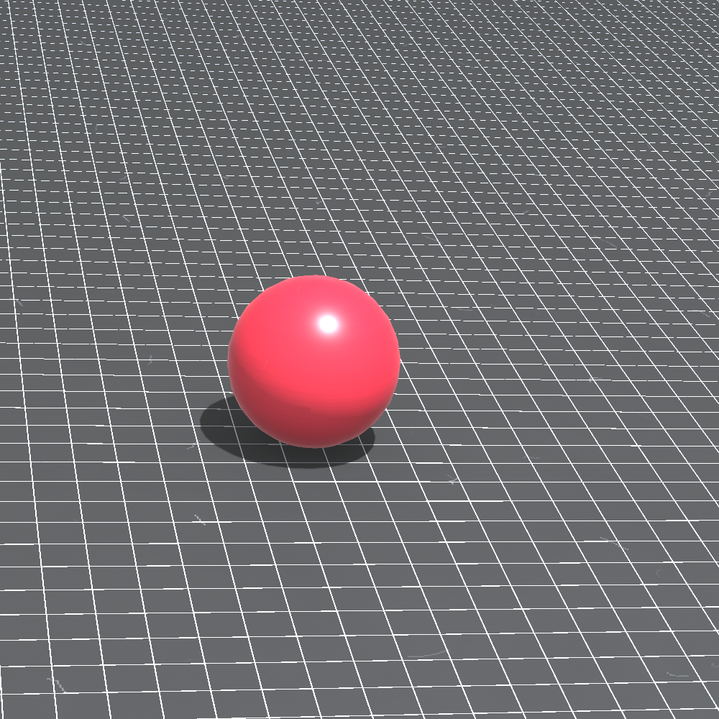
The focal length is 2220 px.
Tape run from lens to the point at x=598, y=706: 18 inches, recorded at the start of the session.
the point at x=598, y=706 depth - 18 inches
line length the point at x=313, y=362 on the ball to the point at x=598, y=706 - 4.7 inches
